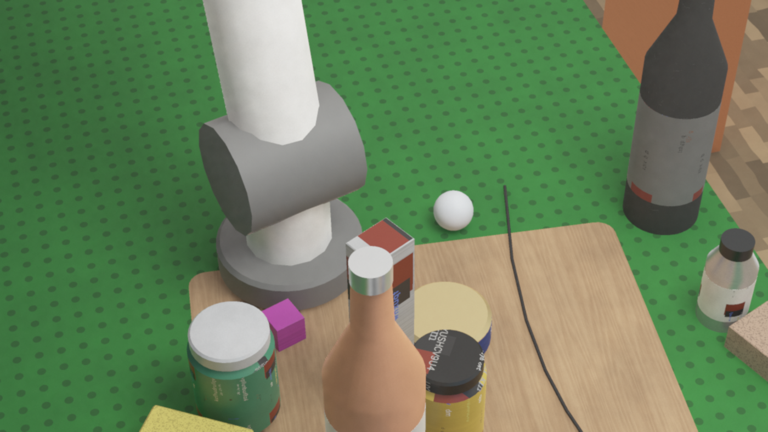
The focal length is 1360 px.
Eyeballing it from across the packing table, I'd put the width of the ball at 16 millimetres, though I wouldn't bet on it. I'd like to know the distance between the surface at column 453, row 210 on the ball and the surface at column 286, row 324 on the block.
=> 213 millimetres or so.
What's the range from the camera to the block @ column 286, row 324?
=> It's roughly 1234 millimetres from the lens.
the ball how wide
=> Close to 39 millimetres.
